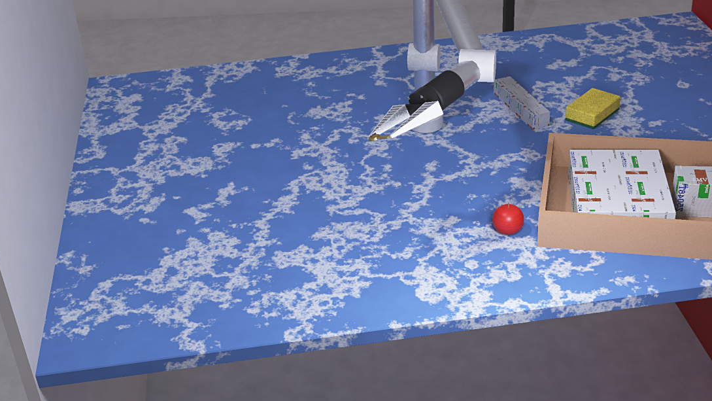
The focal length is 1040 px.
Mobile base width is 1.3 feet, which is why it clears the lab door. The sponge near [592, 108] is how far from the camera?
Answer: 7.5 feet
